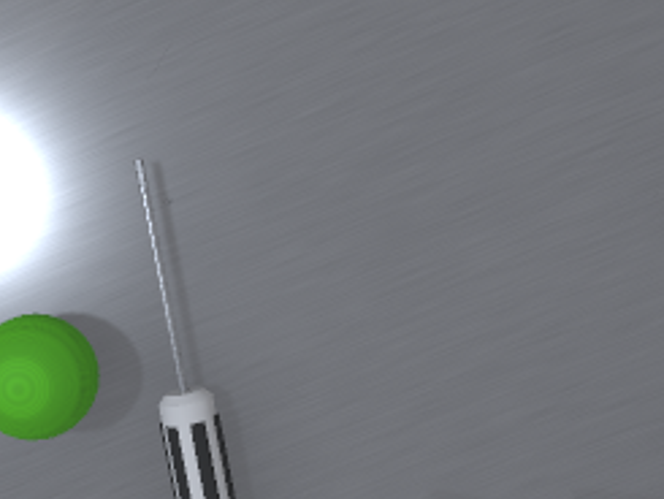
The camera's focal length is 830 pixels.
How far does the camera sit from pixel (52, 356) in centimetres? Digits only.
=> 25.3
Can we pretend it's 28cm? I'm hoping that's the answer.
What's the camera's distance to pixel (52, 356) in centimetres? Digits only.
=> 25.3
